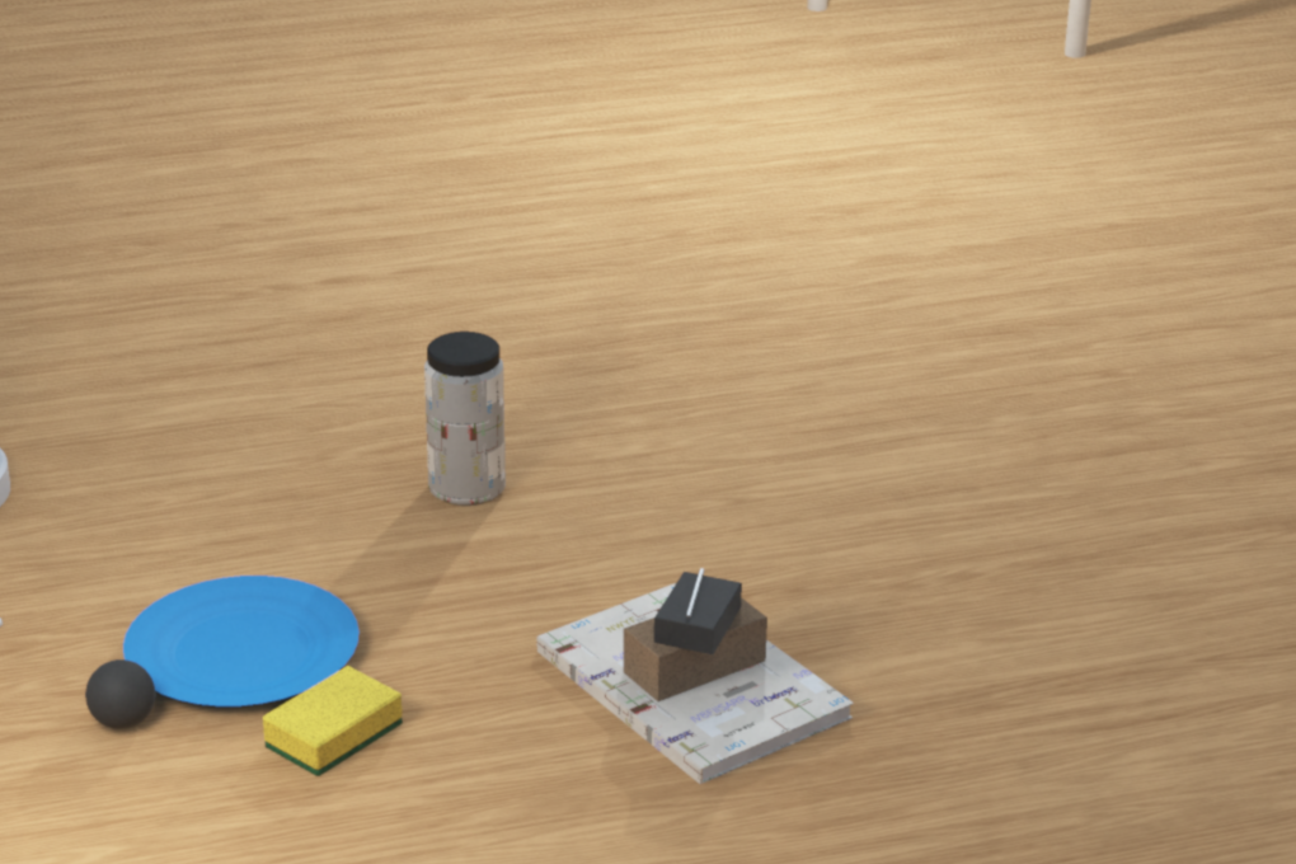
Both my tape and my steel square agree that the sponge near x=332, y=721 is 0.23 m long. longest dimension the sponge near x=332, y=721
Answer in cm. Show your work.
Actual size ≈ 23.0 cm (given)
No estimate is needed, so the answer is 23.0 cm.
